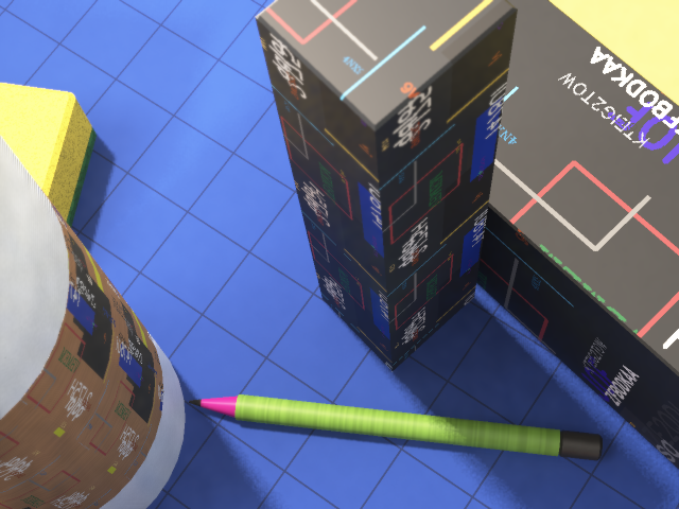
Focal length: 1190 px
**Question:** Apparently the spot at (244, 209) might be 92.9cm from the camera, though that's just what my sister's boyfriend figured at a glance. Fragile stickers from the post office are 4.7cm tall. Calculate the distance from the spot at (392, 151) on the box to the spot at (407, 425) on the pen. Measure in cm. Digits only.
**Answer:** 17.7

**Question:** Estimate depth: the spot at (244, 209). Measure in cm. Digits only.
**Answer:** 46.1

